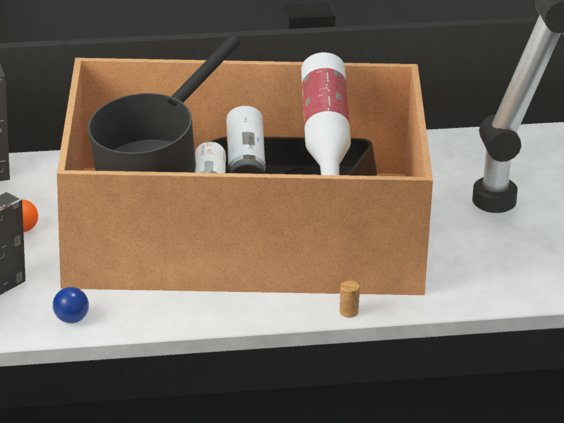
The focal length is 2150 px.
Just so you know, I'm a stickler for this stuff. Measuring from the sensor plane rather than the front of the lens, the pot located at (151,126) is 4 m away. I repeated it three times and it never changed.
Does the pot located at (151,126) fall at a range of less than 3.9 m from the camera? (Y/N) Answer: N
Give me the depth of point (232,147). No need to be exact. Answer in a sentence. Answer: The z-distance from the camera to point (232,147) is 4 m.
